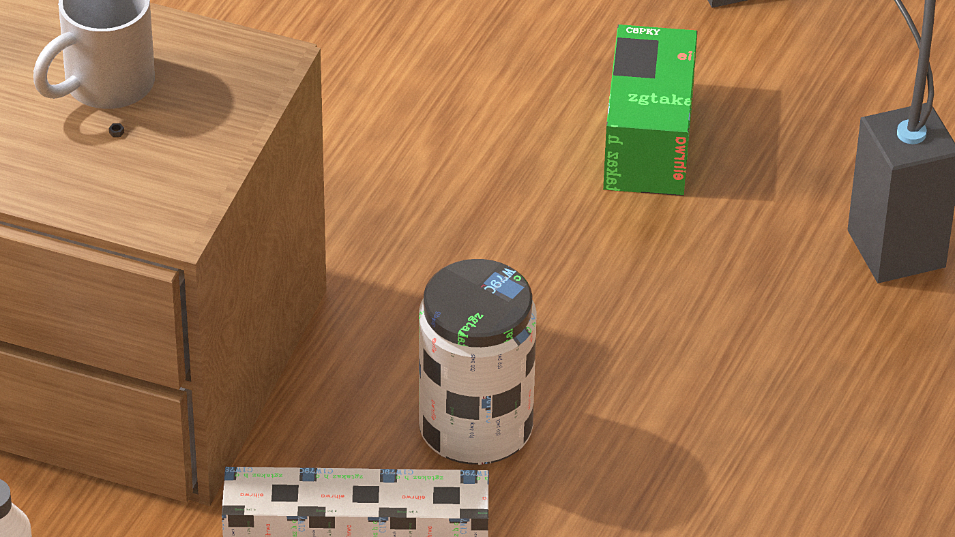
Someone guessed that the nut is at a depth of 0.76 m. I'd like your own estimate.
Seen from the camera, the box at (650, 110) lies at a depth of 3 m.
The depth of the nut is 2.7 m.
